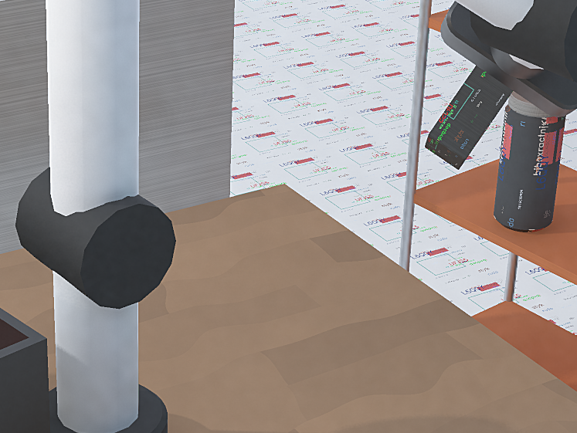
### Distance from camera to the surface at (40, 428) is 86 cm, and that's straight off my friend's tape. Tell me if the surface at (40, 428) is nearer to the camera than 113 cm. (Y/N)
Y

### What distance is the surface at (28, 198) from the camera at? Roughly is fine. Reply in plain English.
Along the camera's viewing axis, the surface at (28, 198) is 91 cm out.

